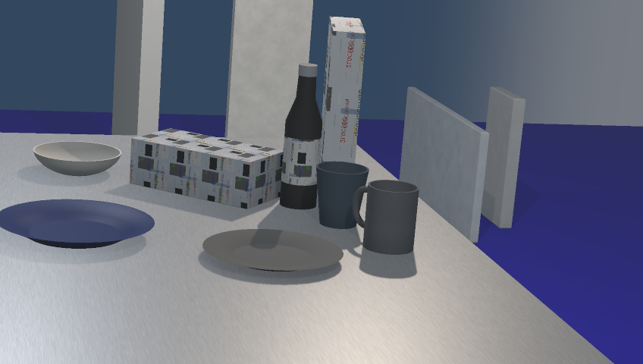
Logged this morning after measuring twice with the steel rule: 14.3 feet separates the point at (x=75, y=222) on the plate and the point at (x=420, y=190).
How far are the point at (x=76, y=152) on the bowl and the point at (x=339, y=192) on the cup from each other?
2.2 feet.
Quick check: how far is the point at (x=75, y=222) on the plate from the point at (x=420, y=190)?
14.3 feet.
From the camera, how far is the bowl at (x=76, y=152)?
9.9 feet.
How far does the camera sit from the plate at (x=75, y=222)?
8.4 feet.
